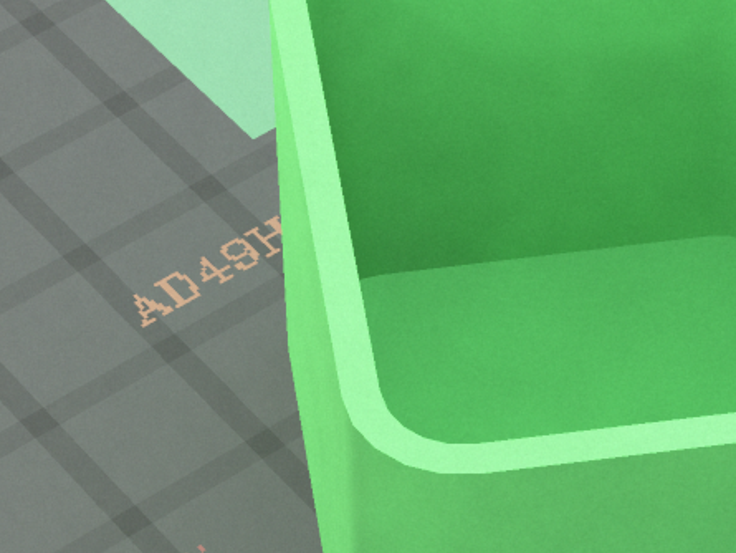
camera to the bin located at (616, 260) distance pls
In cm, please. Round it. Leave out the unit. 65
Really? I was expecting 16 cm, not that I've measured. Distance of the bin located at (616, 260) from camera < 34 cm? No.
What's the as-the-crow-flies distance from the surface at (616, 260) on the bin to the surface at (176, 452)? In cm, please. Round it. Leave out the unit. 8
